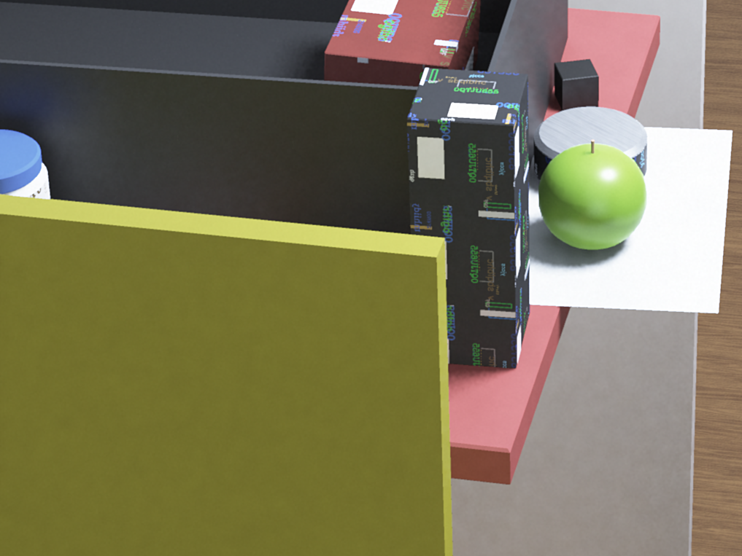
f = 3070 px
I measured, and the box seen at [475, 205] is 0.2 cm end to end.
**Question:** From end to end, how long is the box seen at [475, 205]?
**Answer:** I think there's been a mix-up: it looks like 0.2 meters, not 0.2 cm.

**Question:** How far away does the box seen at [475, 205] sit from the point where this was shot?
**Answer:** 2.02 meters

